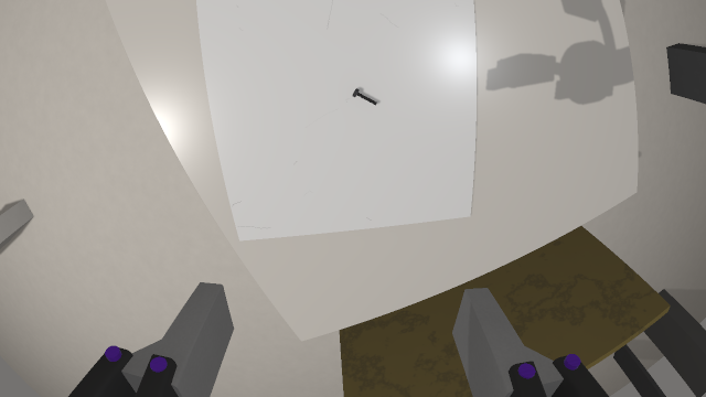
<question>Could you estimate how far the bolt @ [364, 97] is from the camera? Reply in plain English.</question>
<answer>Measured from the camera, the bolt @ [364, 97] is 13.3 in away.</answer>
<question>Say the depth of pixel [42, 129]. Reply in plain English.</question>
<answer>The camera is separated from pixel [42, 129] by 40.7 in.</answer>
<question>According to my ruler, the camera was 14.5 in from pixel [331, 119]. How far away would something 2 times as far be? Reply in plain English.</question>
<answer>That comes to 29 in.</answer>
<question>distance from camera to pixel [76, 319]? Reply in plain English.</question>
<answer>Measured from the camera, pixel [76, 319] is 62.5 in away.</answer>
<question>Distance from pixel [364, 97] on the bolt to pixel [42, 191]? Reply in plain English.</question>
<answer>The 3D distance between pixel [364, 97] on the bolt and pixel [42, 191] comes to 75.4 in.</answer>
